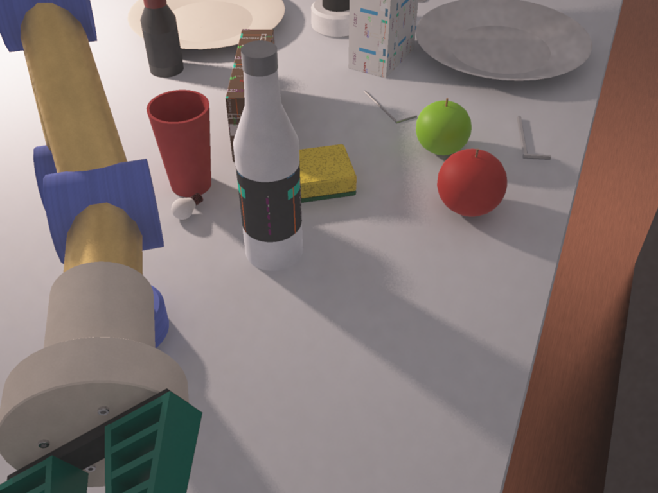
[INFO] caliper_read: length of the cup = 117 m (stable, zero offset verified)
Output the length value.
I think there's been a mix-up: it looks like 117 mm, not 117 m.
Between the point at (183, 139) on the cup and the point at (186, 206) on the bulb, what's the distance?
roughly 72 mm
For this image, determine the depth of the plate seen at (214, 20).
roughly 1129 mm
